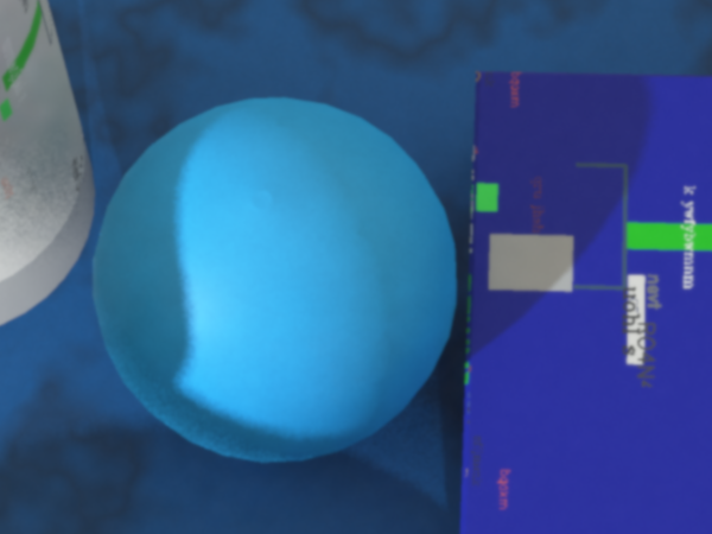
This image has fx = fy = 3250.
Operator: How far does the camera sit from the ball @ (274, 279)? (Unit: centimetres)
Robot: 47.8 cm
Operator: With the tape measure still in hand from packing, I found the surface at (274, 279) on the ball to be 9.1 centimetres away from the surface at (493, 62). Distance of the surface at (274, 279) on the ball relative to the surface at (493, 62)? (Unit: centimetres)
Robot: 9.1 cm
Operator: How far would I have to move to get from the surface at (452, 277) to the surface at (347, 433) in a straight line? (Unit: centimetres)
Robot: 2.9 cm
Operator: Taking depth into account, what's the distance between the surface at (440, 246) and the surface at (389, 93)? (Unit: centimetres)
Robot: 6.3 cm
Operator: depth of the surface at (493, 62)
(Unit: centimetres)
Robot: 55.6 cm
